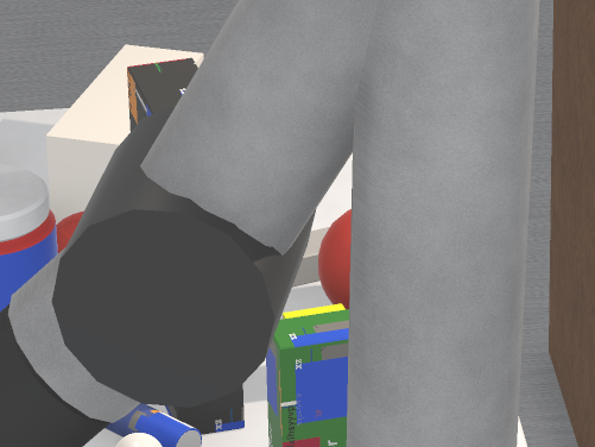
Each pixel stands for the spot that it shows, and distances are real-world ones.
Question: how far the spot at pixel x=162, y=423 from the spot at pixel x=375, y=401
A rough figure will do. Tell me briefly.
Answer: It comes to 0.4 m.

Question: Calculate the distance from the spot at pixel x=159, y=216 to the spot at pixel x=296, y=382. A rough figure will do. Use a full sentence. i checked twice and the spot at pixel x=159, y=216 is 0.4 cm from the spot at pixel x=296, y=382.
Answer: Roughly 0.4 m. The 0.4 cm figure must have the wrong number or unit.

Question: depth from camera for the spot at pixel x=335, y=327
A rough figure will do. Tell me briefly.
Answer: It's roughly 1.7 m from the lens.

